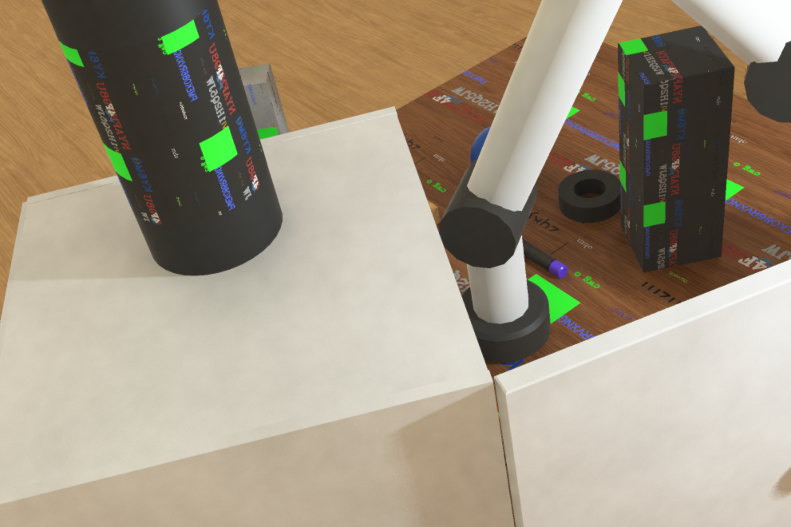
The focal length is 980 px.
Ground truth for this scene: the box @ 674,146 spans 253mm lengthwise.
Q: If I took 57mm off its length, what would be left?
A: 196mm.
